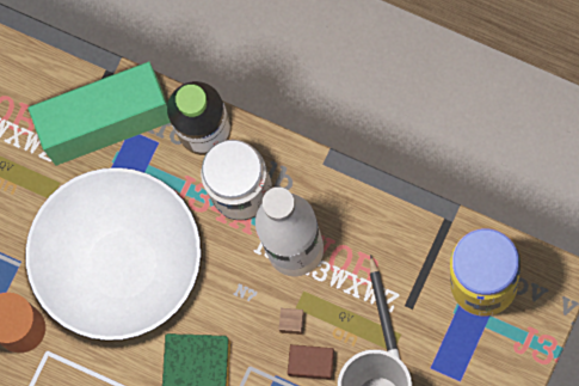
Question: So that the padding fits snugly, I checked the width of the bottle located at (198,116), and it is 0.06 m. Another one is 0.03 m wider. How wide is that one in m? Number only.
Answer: 0.09

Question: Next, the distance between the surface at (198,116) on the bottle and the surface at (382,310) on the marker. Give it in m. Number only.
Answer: 0.3

